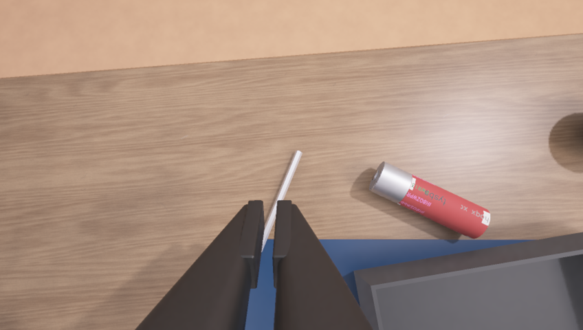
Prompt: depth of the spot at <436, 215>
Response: 18.4 centimeters

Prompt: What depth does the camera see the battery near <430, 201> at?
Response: 18.1 centimeters

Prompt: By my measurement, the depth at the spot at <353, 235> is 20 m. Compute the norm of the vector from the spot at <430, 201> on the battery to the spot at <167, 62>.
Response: 89 centimeters

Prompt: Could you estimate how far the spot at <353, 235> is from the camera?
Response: 20 m can't be right. It looks like about 19.8 centimeters.

